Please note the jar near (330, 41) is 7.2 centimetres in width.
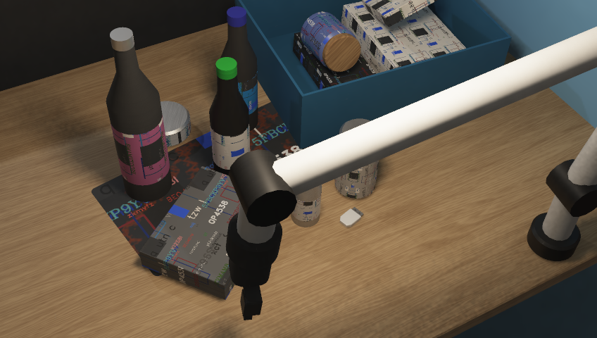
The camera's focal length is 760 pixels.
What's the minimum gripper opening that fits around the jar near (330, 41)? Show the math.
Real span ~ 7.2 cm (your figure)
Answer: 7.2 cm
